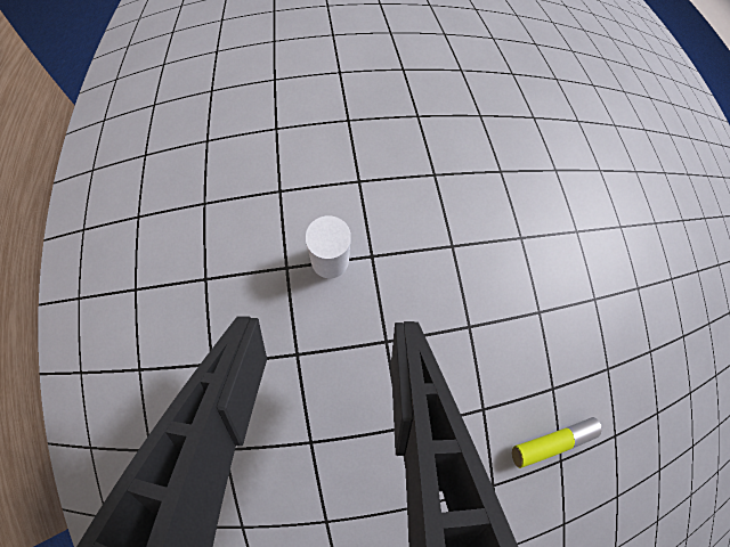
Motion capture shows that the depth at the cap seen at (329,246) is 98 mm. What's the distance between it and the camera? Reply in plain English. In camera coordinates, the cap seen at (329,246) has a depth of 98 mm.
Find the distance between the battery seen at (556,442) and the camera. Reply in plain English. The camera sees the battery seen at (556,442) at a depth of 102 mm.
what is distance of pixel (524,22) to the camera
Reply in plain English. The z-distance from the camera to pixel (524,22) is 169 mm.
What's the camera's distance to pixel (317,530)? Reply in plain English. In camera coordinates, pixel (317,530) has a depth of 98 mm.
